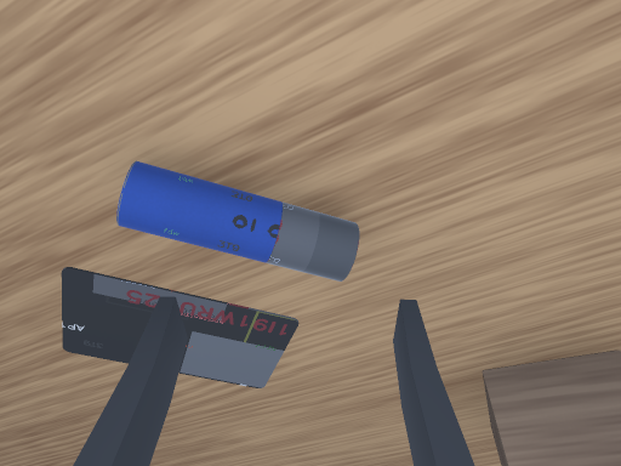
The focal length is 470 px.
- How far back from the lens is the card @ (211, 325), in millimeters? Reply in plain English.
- Close to 183 mm.
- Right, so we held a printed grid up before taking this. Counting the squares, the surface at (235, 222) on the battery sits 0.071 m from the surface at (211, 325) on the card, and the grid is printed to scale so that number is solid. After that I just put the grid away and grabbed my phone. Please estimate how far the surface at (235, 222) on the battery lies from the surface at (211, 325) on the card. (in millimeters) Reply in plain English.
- I get 71 mm.
